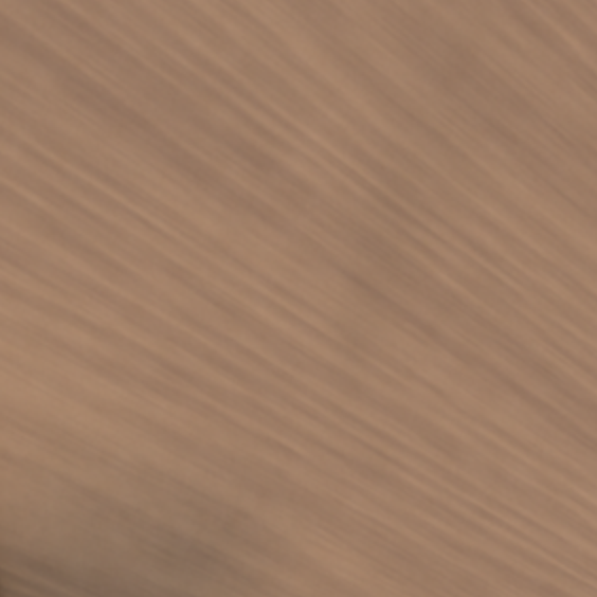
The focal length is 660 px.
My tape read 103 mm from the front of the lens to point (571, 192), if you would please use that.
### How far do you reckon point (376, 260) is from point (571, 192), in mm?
30

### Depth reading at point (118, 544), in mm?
95

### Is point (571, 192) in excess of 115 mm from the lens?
no

